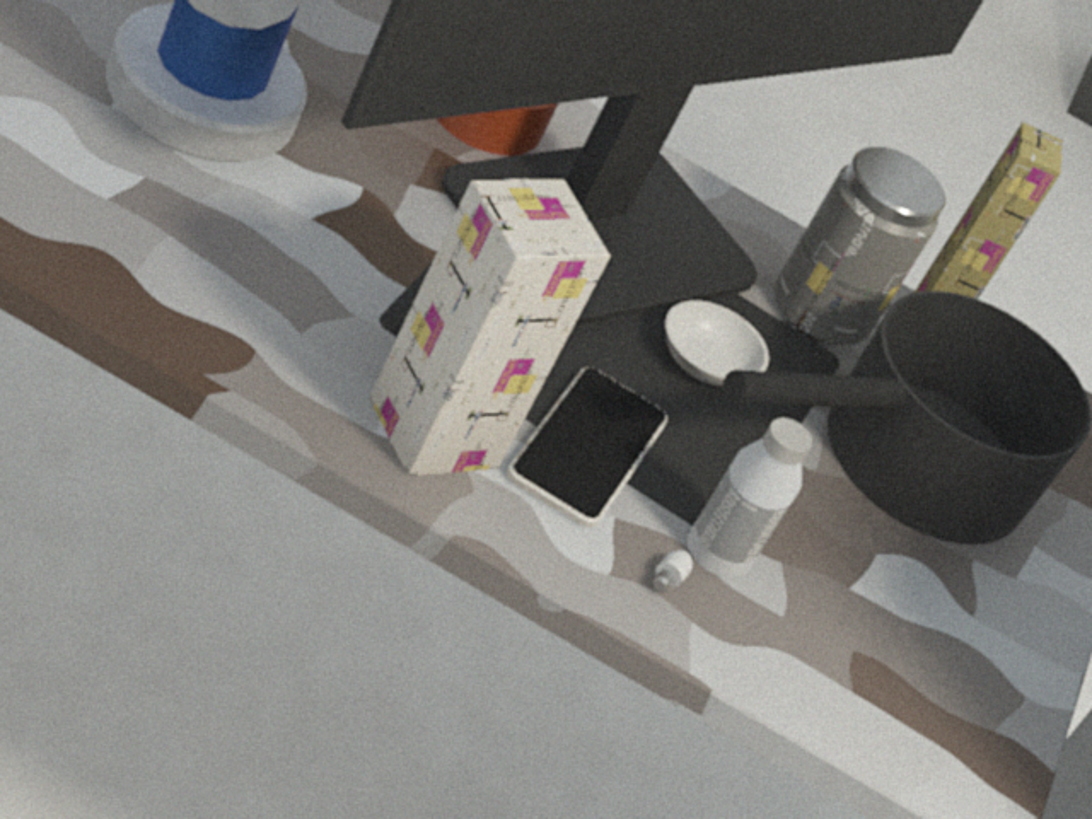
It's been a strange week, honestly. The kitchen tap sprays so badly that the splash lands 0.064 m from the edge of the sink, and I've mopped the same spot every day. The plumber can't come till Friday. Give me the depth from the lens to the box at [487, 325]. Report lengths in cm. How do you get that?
True size: about 9.7 cm
Edge pixels: (417, 295), (552, 359)
Size in the image = sqrt((552 - 417)^2 + (359 - 295)^2) = 149 px
Focal length: about 2590 px
Depth = focal length * true size / size in the image = 2590 * 9.7 / 149 = 168.6 cm
